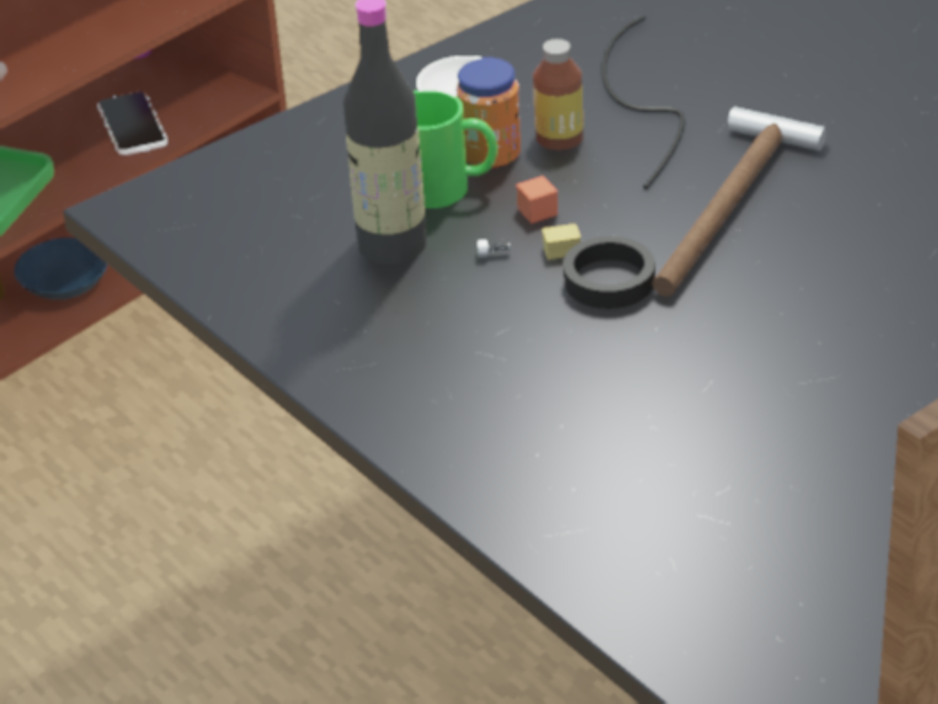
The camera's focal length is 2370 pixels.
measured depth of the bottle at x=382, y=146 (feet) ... 8.1
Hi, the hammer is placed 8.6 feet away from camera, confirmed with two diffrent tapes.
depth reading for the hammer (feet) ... 8.6
